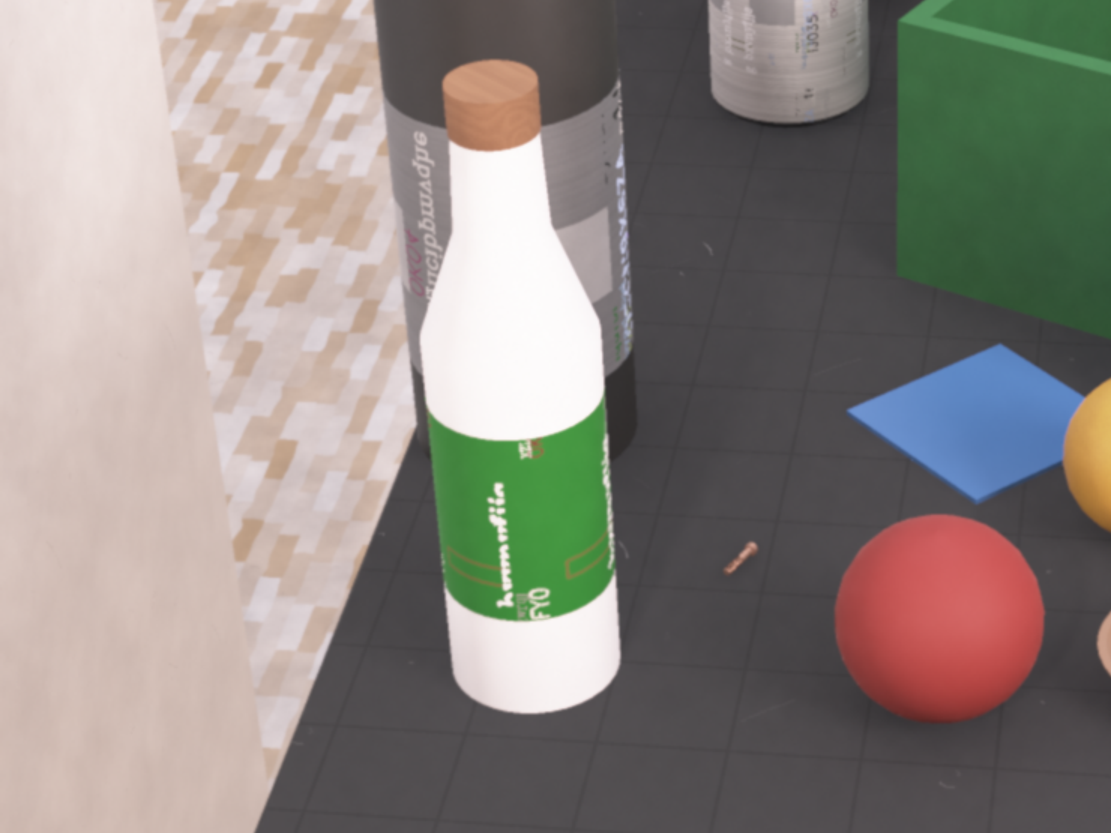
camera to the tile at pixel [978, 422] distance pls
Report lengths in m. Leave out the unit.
1.222

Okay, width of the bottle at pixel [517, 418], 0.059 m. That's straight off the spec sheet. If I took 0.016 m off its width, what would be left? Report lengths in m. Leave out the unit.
0.043

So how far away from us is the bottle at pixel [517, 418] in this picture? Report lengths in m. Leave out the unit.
1.017

